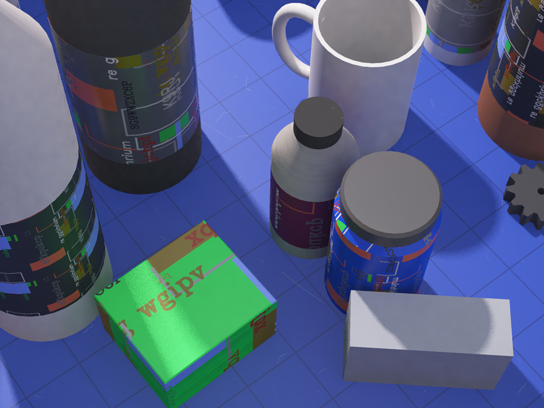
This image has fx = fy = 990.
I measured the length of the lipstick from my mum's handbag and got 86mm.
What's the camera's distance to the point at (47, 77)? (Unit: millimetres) 474
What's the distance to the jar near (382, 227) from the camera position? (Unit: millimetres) 566
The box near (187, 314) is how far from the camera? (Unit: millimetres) 611
